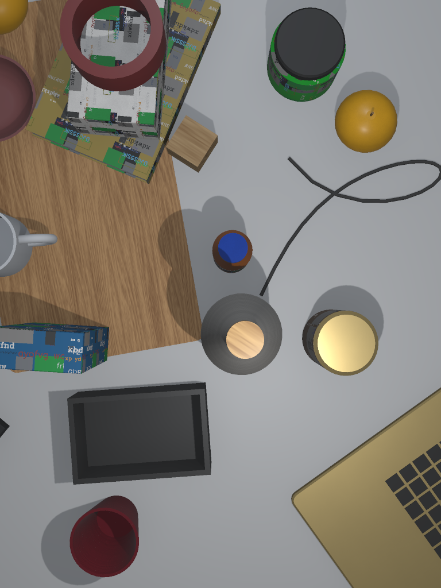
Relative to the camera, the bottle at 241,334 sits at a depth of 26 inches.
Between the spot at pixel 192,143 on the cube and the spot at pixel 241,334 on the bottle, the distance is 13 inches.
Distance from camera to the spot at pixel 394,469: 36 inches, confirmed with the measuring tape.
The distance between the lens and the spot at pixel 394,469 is 36 inches.
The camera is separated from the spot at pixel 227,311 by 28 inches.
